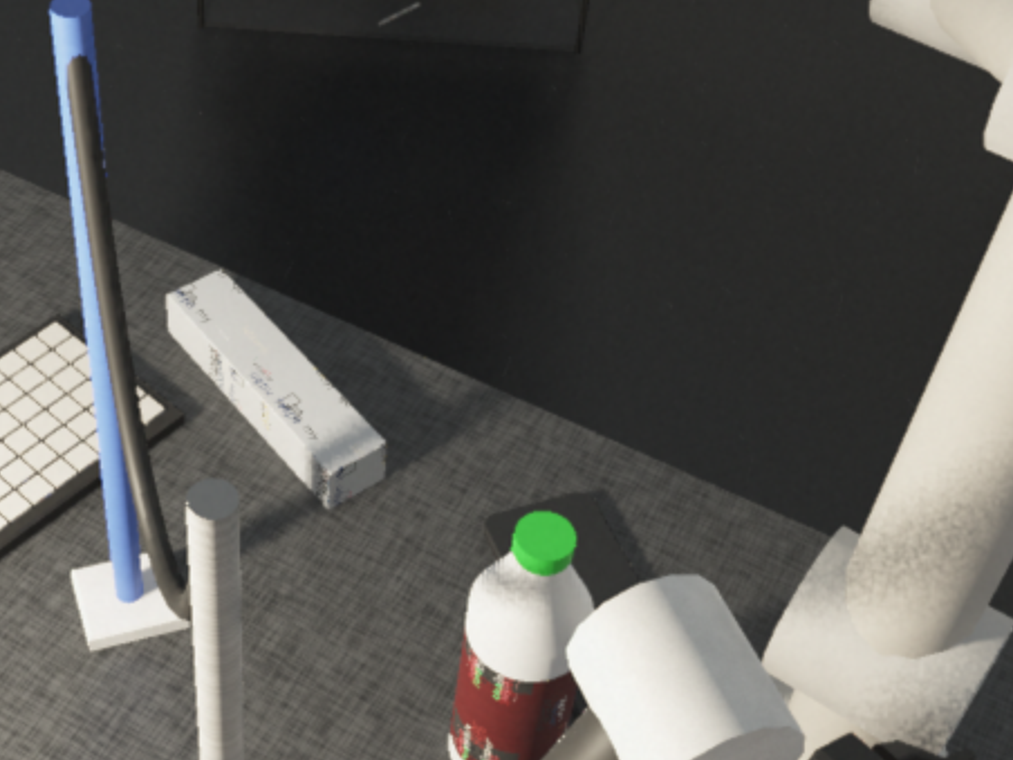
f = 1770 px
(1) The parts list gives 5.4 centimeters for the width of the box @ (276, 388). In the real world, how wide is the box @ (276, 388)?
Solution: 5.4 centimeters
